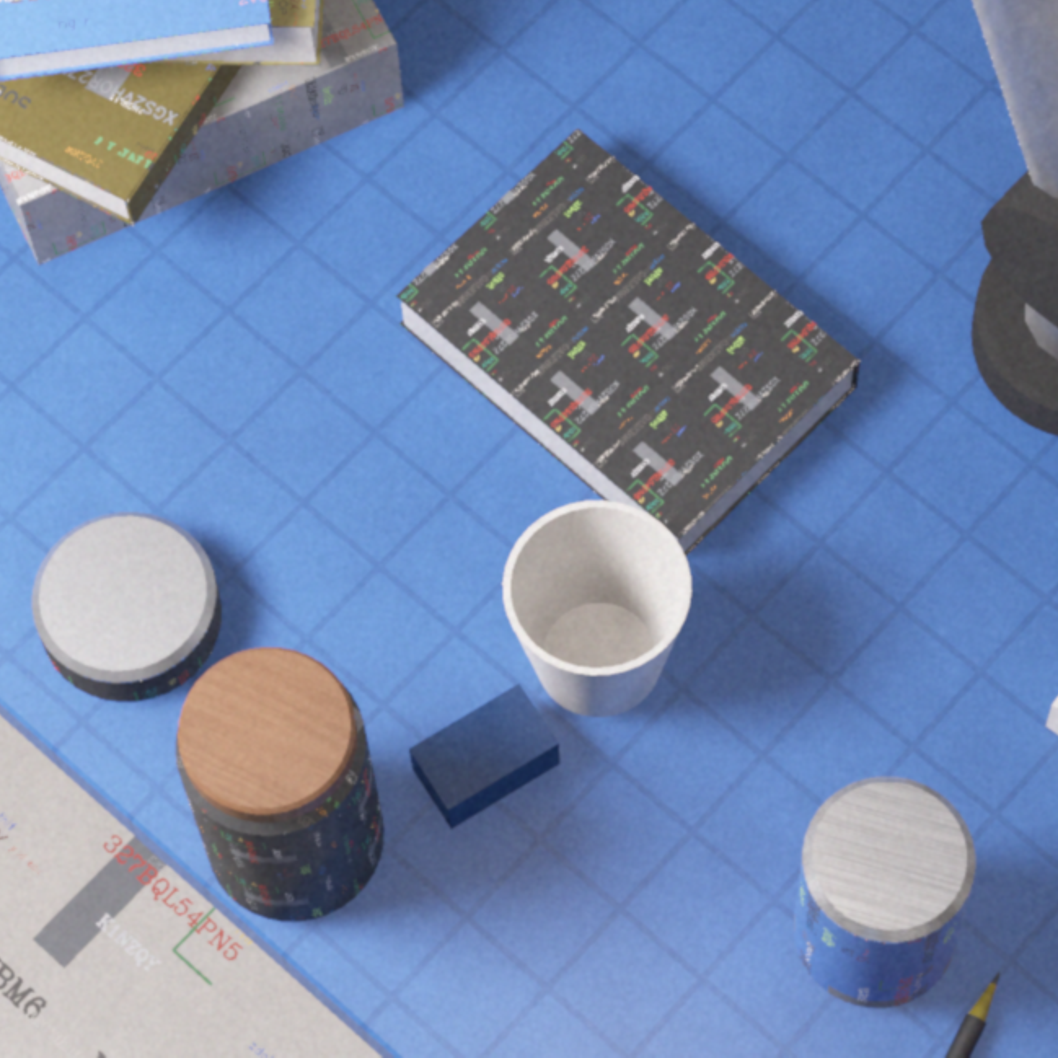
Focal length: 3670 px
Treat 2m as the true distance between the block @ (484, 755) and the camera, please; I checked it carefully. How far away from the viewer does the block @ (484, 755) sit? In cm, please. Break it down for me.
Distance from the camera ≈ 200.0 cm, as given
No estimate is needed, so the answer is 200.0 cm.
